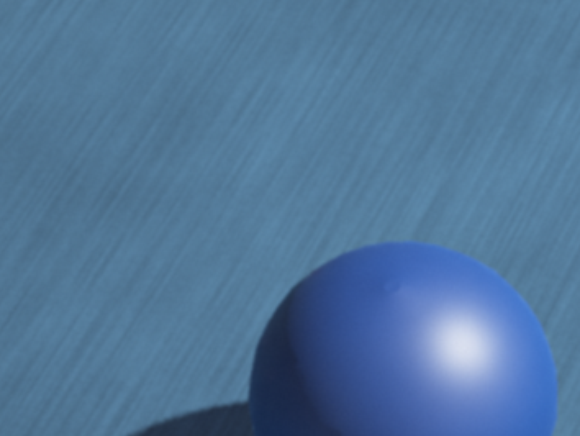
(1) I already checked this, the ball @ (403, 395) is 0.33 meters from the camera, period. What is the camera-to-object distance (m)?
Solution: 0.33 meters
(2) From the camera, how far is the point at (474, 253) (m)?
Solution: ~0.39 meters
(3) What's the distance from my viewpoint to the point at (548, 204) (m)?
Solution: ~0.39 meters
